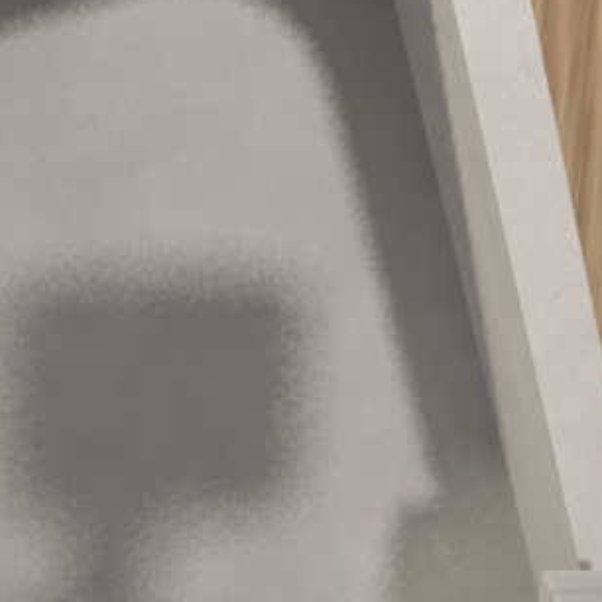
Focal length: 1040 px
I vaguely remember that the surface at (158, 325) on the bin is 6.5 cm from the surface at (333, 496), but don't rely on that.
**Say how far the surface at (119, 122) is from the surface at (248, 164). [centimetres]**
2.4 cm.

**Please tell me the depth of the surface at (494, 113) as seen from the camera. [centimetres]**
10.6 cm.

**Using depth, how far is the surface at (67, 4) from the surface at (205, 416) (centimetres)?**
8.1 cm.

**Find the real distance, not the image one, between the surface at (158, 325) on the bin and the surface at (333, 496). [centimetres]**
5 cm.

